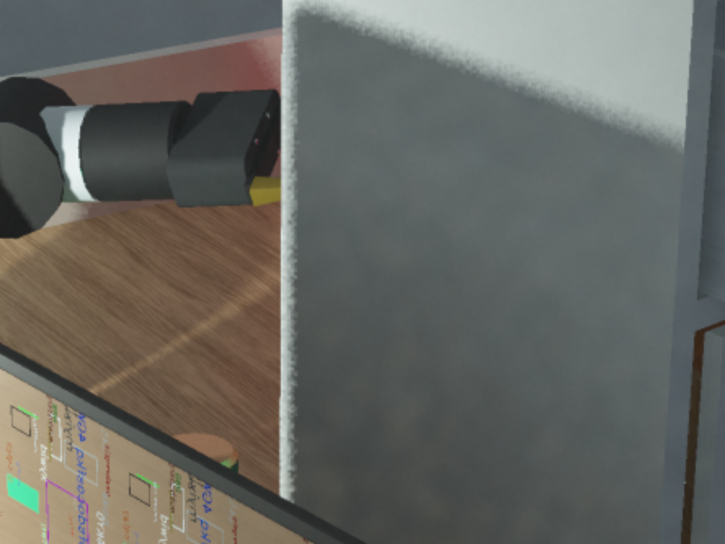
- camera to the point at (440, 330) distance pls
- 1.55 m
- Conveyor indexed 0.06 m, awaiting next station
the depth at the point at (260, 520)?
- 1.36 m
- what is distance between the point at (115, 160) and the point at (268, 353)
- 0.45 m
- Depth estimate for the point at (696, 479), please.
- 1.47 m
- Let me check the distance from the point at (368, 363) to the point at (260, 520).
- 0.26 m
